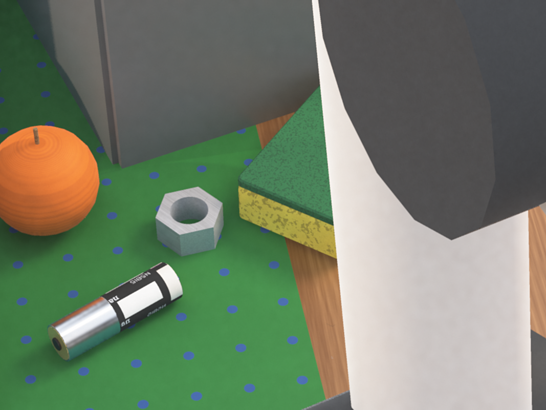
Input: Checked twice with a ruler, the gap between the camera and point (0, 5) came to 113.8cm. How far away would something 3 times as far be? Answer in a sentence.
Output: Going by the figure you gave, it's 341.4cm.
